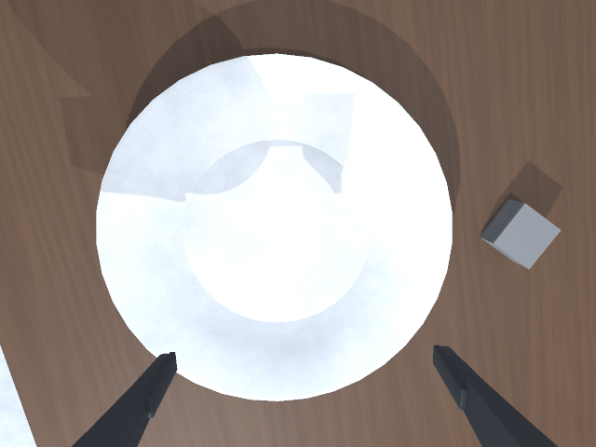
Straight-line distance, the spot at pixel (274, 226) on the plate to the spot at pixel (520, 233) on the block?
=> About 15.7 cm, straight-line.
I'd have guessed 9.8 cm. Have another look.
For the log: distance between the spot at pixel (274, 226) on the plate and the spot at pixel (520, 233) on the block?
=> The distance is about 15.7 cm.
